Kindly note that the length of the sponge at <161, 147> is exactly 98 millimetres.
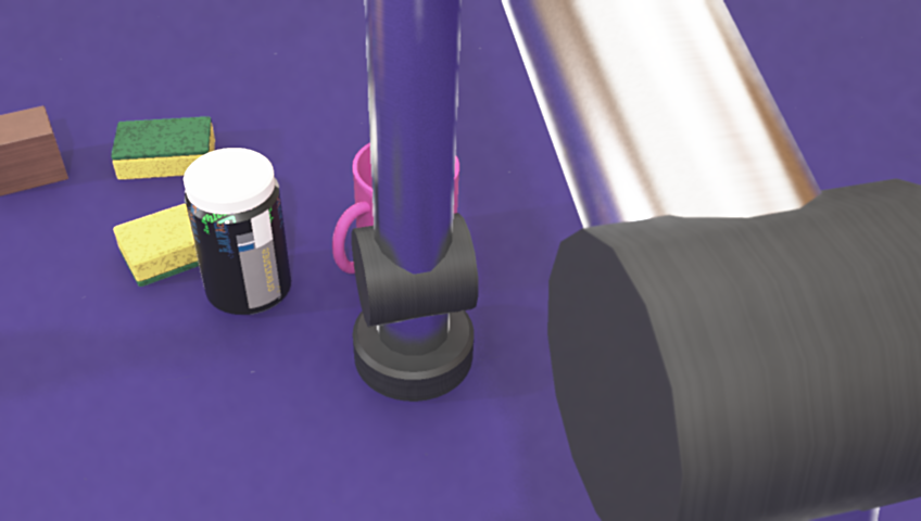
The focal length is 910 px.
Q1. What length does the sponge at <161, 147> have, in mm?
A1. 98

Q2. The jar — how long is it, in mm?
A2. 141

